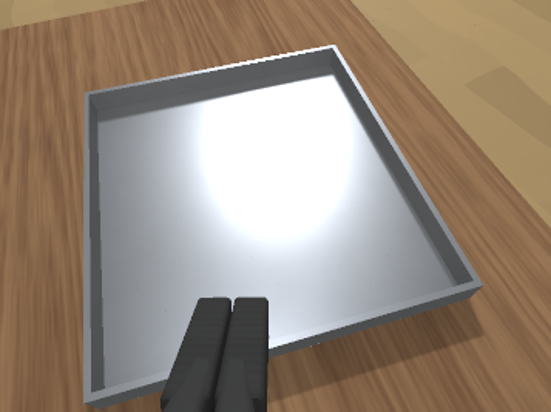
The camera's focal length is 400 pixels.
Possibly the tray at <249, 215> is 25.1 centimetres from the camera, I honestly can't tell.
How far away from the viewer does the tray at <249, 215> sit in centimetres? 28.7 cm
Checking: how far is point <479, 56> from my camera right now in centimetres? 38.7 cm
